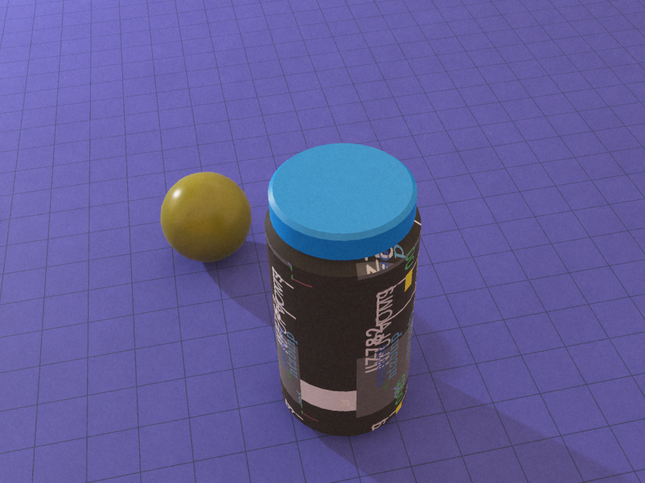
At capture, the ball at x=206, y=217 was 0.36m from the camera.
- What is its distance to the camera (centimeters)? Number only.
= 36
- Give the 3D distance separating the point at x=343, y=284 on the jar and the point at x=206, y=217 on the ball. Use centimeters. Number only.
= 12.8
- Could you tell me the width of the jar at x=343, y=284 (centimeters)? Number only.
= 5.1
